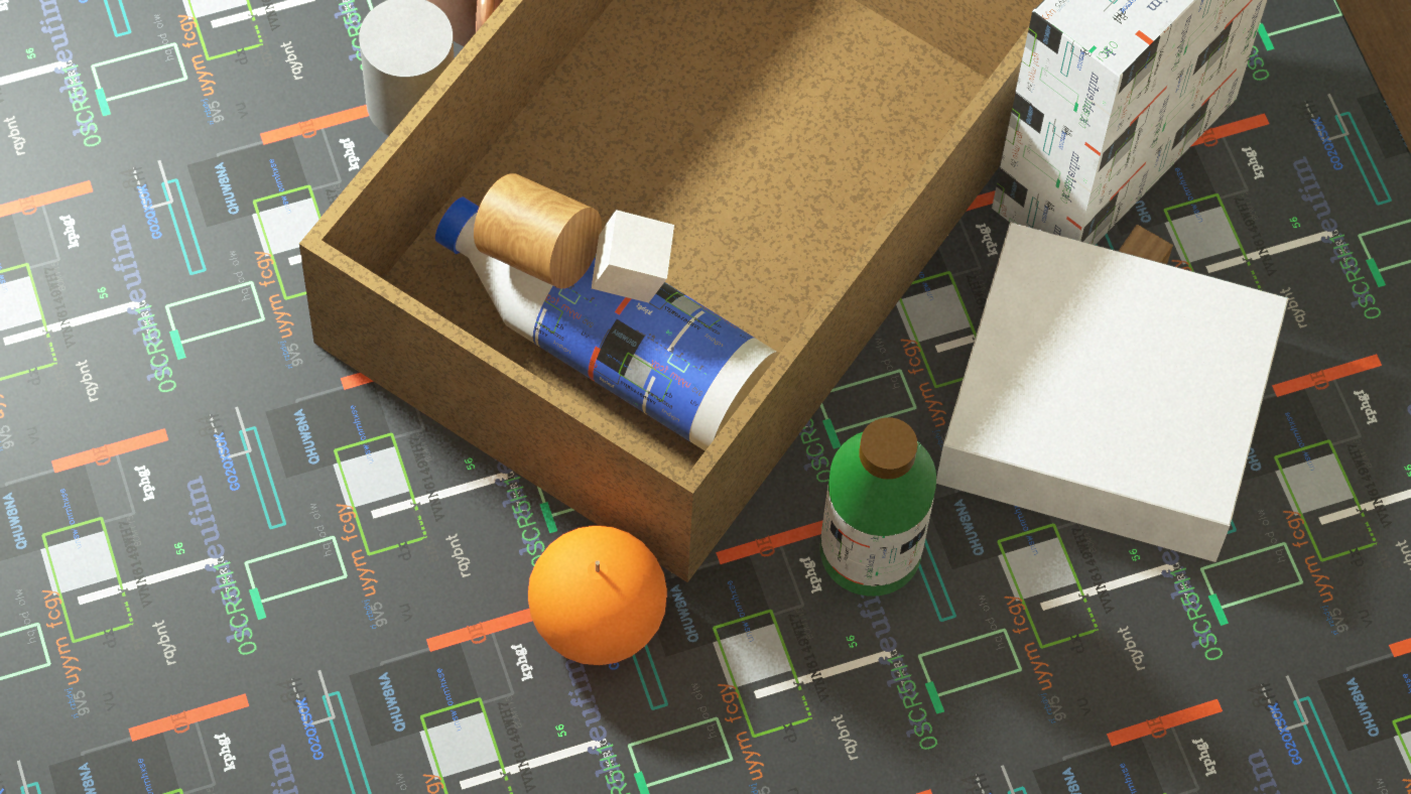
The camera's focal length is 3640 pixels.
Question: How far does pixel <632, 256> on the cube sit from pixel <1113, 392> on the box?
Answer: Roughly 28 cm.

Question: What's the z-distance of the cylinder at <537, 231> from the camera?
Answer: Looks like 198 cm.

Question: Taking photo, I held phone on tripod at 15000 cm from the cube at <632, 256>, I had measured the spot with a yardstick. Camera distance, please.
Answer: It looks closer to 198 cm, so I'd double-check that 15000 cm.

